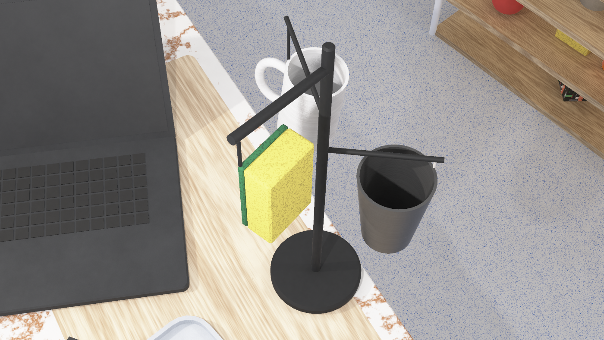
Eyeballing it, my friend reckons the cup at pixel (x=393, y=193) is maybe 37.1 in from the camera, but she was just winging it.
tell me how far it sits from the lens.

35.6 in

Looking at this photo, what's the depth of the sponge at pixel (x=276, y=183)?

27.7 in

